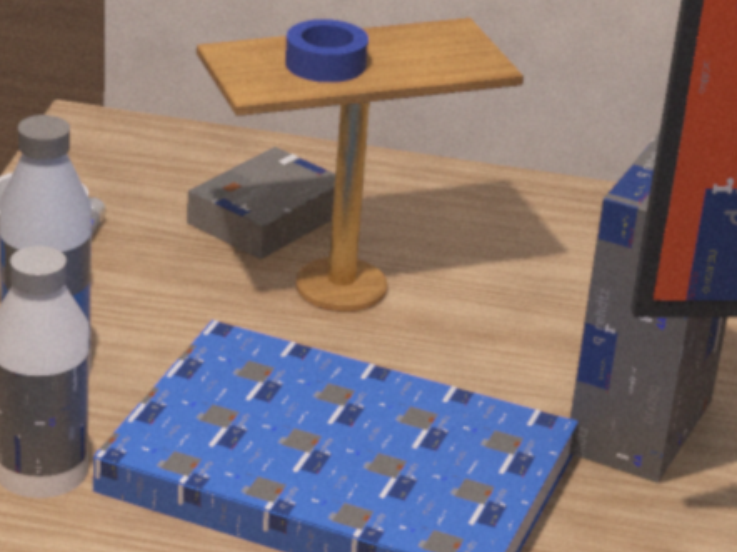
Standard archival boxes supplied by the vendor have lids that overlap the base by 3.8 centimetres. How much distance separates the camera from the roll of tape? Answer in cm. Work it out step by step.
Actual size ≈ 4.8 cm
Edge pixels: (285, 50), (365, 50)
Apparent size = 365 − 285 = 80 px
Focal length ≈ 2140 px
Distance = focal length × actual size ÷ apparent size = 2140 × 4.8 ÷ 80 = 128.4 cm
